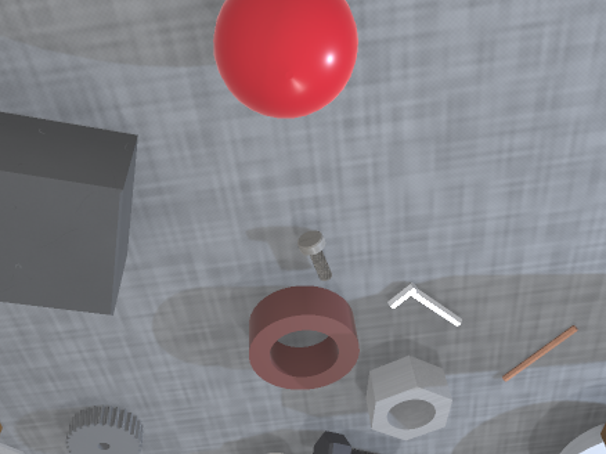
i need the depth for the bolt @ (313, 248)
0.263m.
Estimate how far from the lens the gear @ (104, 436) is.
0.33m.
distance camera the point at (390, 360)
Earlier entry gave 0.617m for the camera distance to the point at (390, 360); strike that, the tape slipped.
0.326m.
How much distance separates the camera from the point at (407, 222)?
0.273m.
